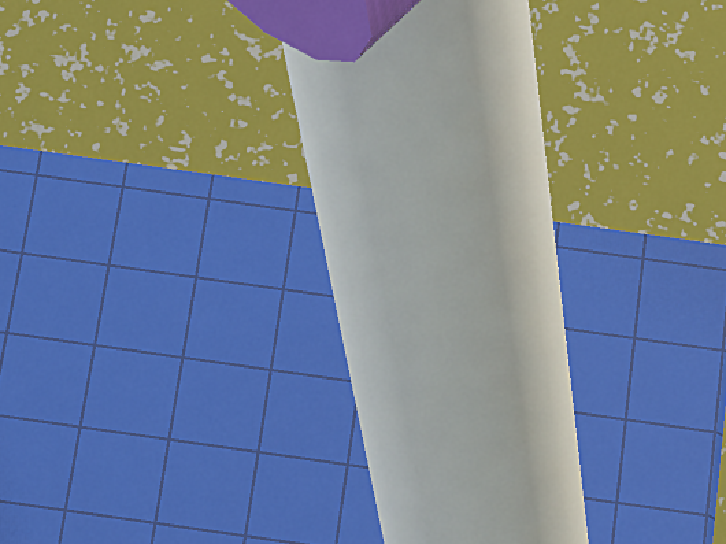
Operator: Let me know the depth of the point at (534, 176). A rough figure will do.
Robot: 67 cm
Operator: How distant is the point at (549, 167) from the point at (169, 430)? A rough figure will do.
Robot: 83 cm
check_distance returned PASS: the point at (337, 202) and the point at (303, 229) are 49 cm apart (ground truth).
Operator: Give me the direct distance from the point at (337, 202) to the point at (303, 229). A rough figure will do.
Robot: 49 cm
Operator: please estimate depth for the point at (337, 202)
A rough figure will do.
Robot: 67 cm
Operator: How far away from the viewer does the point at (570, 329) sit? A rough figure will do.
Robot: 115 cm
